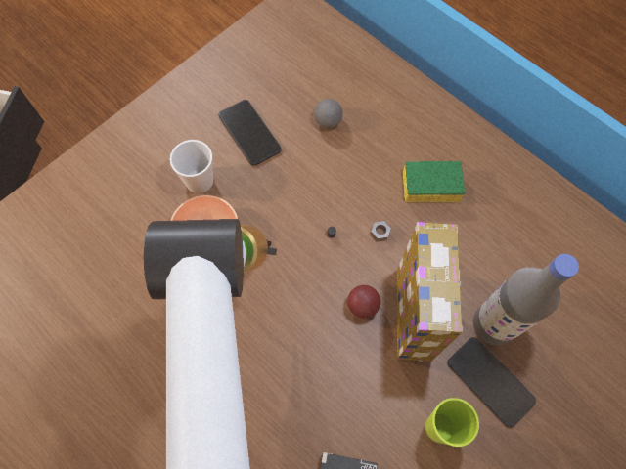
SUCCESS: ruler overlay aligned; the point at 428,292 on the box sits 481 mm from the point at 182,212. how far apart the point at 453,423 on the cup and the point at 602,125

The point at 453,423 on the cup and the point at 602,125 are 591 mm apart.

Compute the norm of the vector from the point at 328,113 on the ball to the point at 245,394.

Going straight from the point at 328,113 on the ball to the point at 245,394 covers 535 mm.

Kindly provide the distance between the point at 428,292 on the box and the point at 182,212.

Going straight from the point at 428,292 on the box to the point at 182,212 covers 481 mm.

